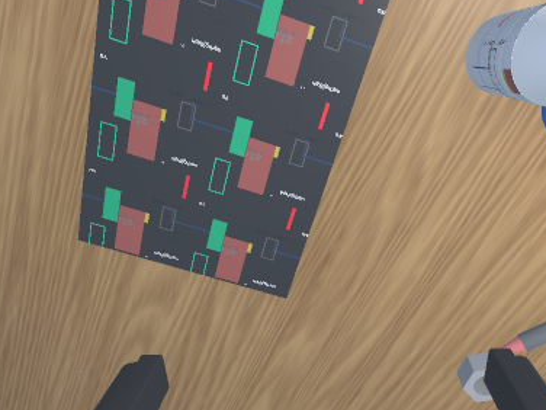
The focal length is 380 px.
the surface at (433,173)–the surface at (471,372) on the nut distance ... 191 millimeters
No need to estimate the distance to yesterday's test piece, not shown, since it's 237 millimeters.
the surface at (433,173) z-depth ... 283 millimeters
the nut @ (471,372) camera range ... 323 millimeters
